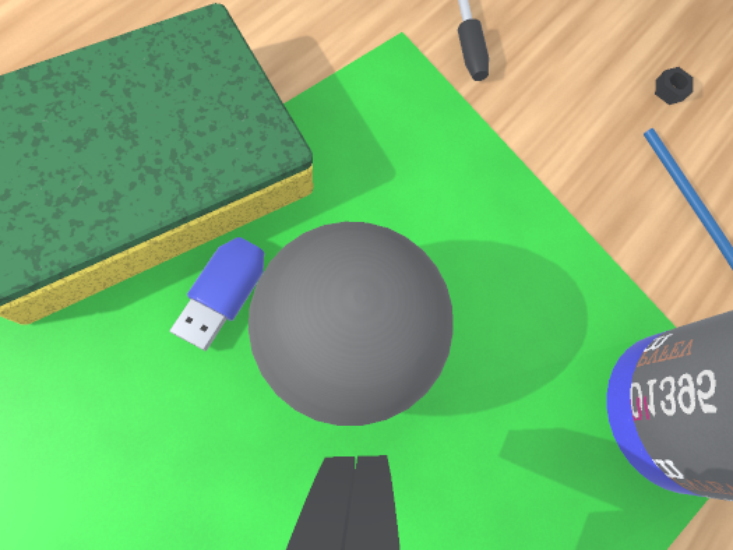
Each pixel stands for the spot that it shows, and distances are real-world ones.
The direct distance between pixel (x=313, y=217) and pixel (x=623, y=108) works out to 13.8 centimetres.
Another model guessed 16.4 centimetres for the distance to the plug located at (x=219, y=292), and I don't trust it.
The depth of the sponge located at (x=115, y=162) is 16.1 centimetres.
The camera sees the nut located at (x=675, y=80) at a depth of 22 centimetres.
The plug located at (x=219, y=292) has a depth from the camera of 16.9 centimetres.
